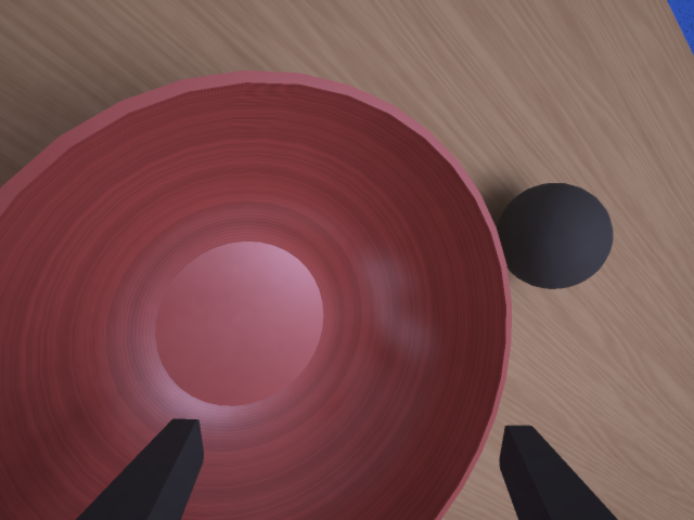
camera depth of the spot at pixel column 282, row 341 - 202 mm
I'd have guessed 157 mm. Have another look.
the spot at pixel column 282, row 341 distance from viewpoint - 202 mm
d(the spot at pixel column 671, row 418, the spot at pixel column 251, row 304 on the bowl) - 393 mm
